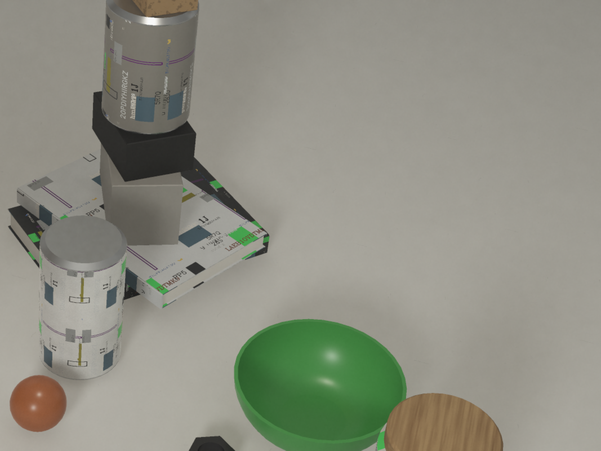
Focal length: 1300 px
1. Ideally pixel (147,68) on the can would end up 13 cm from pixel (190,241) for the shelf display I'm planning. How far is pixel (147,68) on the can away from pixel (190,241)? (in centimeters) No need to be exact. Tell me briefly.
Around 18 cm, point to point.
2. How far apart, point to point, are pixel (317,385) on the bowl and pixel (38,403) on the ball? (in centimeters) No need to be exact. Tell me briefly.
Roughly 23 cm.
